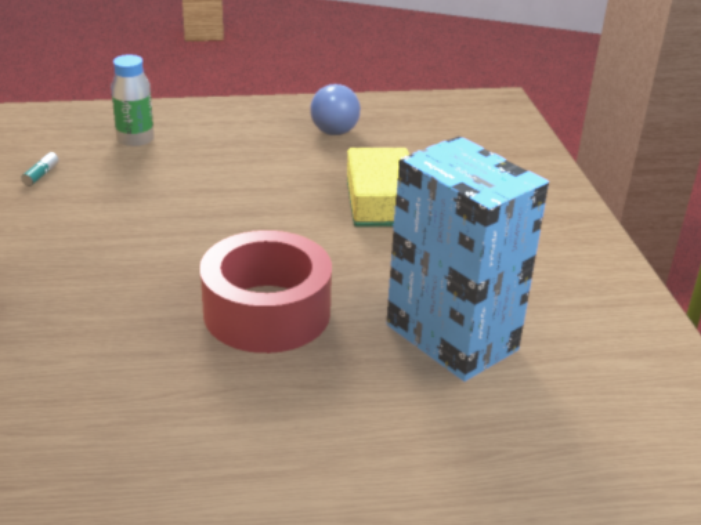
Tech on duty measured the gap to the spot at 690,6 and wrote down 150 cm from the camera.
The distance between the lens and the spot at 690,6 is 150 cm.
